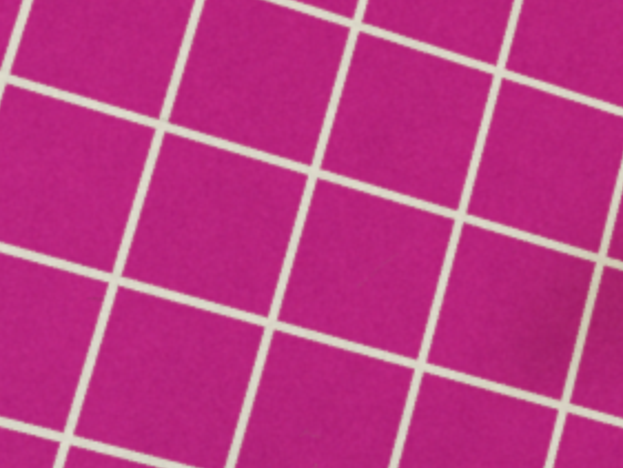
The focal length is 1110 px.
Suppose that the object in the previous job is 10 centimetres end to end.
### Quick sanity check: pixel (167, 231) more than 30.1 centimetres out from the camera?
no

